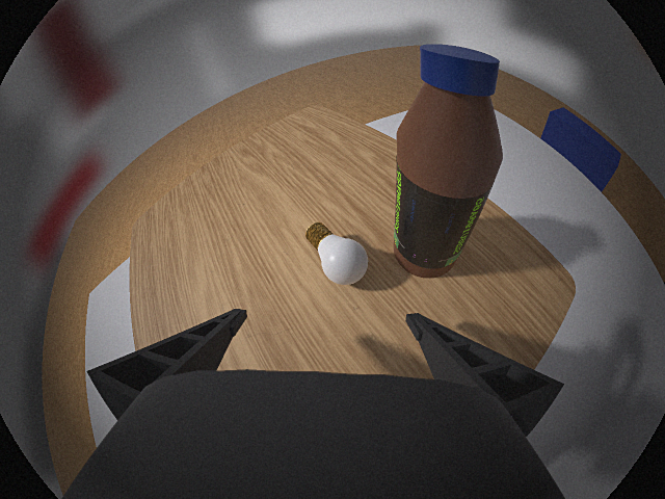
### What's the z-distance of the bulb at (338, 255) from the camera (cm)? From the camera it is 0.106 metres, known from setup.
10.6 centimeters.

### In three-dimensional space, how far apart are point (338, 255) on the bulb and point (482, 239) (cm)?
9 centimeters.

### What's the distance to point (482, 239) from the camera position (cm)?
12 centimeters.

